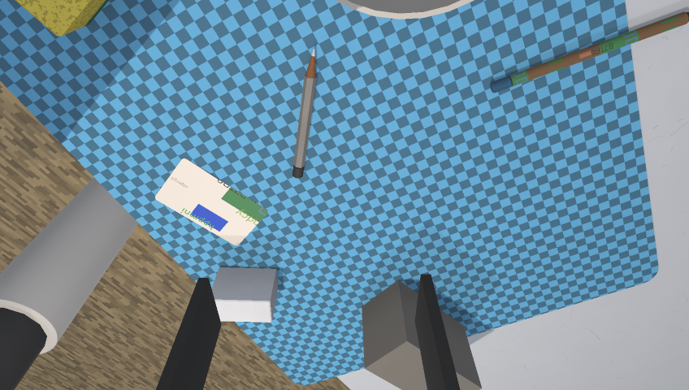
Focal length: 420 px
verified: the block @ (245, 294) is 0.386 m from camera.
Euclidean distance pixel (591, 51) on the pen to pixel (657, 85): 0.07 m.
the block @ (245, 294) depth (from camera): 0.386 m.
